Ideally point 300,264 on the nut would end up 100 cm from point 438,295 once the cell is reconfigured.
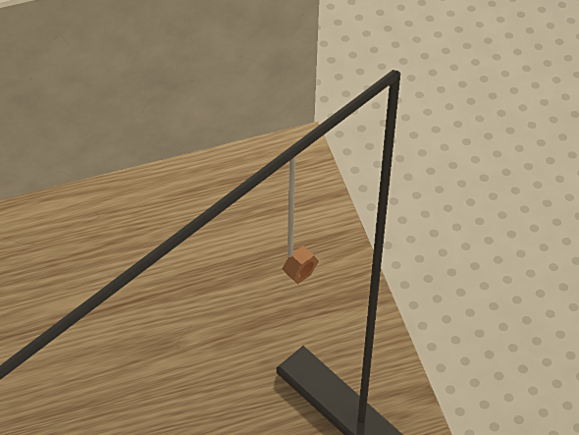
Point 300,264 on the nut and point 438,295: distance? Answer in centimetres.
Roughly 139.8 cm
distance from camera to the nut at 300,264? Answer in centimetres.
Roughly 102.2 cm
